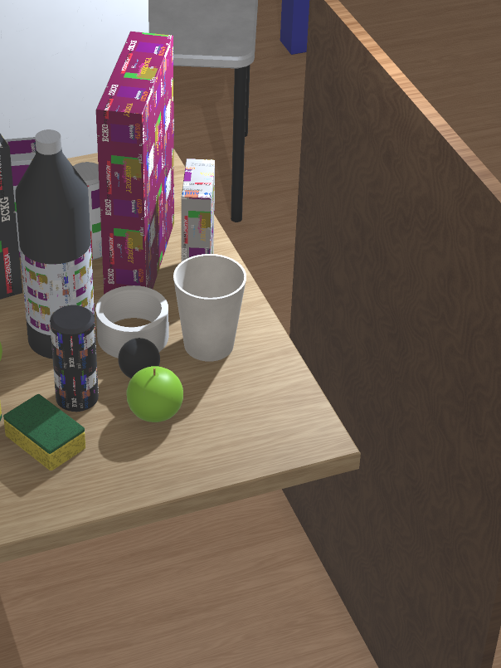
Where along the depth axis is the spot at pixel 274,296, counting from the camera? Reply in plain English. Estimated at 340 cm.
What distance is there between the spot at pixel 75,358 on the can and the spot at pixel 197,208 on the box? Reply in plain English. Approximately 27 cm.
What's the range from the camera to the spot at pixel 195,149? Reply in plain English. That's 385 cm.
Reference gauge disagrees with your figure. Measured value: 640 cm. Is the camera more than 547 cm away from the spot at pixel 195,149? yes
